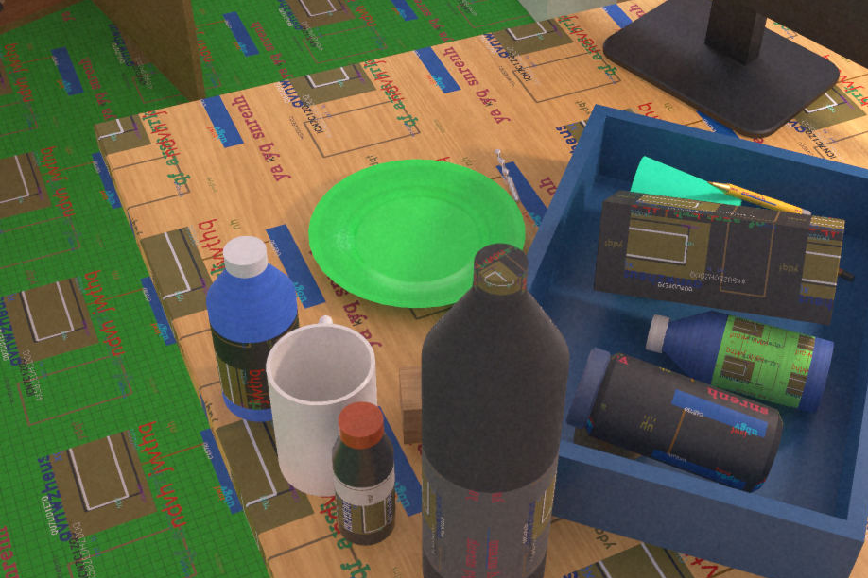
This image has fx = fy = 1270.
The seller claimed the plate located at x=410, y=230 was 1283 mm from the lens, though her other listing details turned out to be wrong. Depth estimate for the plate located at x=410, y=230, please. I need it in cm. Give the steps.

Actual size: about 19.1 cm
Endpoints: (308, 233), (524, 233)
Size in pixels = 524 - 308 = 216 px
Distance = focal length * actual size / size in pixels = 1270 * 19.1 / 216 = 112.3 cm
